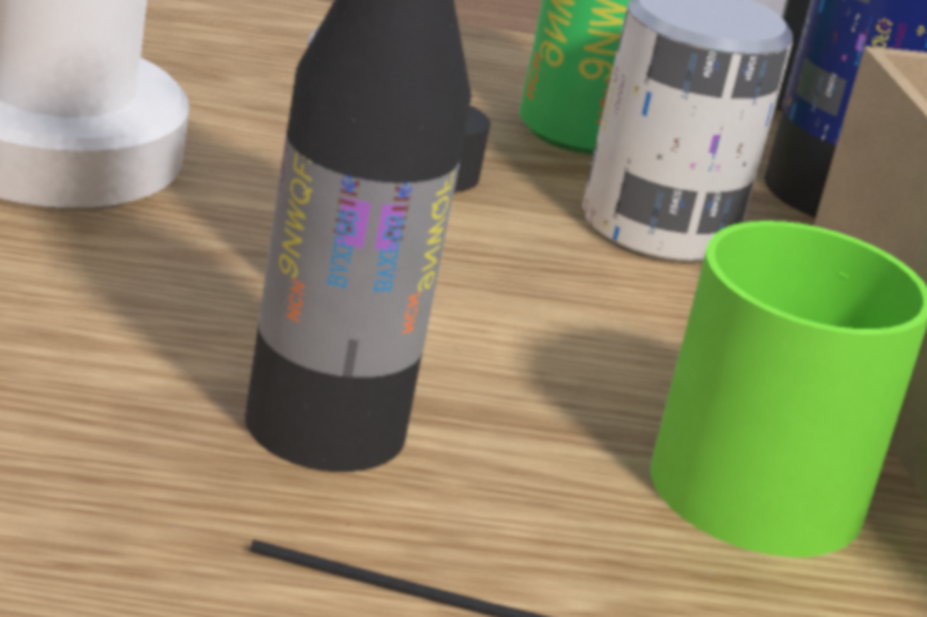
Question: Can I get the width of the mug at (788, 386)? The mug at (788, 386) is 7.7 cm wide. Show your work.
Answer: Physical size ≈ 7.7 cm, as given
So the width is 7.7 cm.
